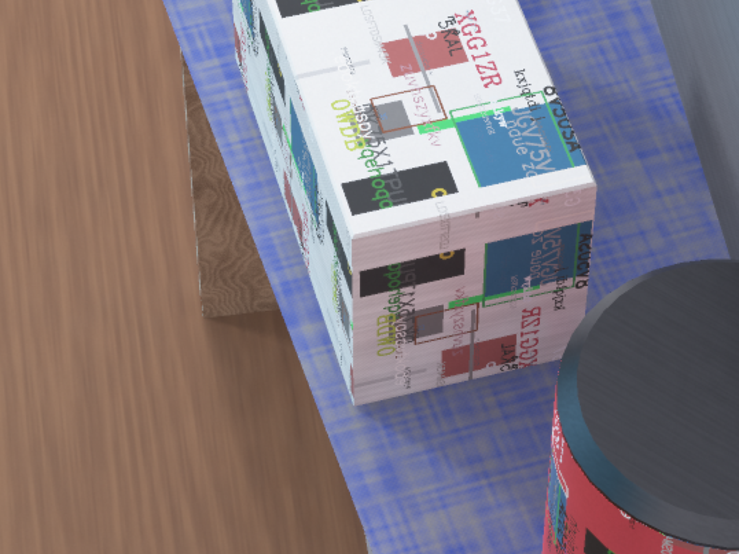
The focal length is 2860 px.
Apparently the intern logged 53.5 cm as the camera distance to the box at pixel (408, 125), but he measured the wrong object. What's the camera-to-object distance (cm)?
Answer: About 69.3 cm.
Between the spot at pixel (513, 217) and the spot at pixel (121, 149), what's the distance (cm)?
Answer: About 107.2 cm.
